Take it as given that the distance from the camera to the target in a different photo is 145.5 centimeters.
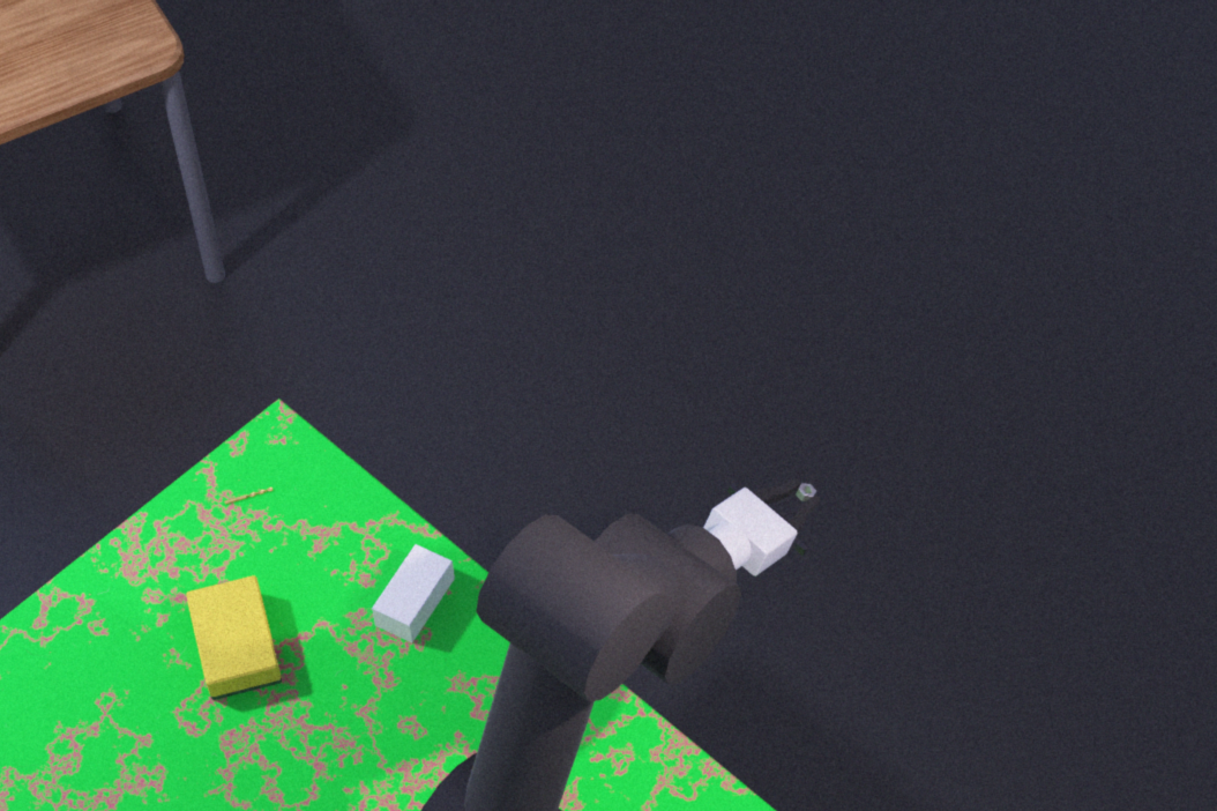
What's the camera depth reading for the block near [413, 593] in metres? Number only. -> 2.32
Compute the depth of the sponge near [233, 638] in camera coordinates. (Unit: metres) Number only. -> 2.29
